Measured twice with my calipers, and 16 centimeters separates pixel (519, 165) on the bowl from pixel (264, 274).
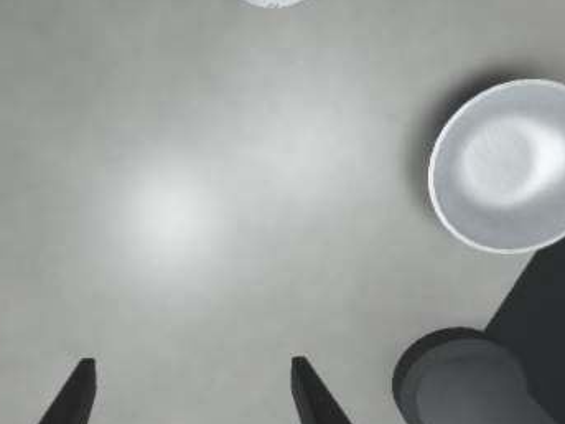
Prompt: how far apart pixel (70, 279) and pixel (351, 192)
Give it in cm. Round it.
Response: It comes to 18 centimeters.

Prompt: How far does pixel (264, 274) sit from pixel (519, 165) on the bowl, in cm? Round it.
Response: Straight line: 16 centimeters.

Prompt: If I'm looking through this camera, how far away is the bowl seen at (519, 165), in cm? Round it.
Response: The depth is 34 centimeters.

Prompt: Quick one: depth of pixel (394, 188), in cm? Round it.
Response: The camera is 34 centimeters from pixel (394, 188).

